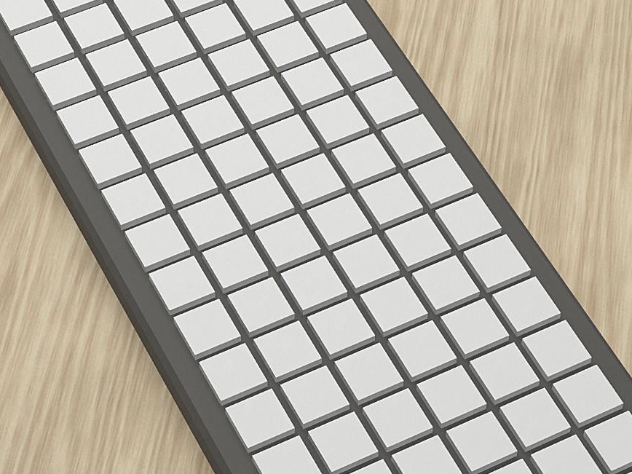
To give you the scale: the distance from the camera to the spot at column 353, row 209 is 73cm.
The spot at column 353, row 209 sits 73cm from the camera.
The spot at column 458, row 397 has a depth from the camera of 68.7cm.
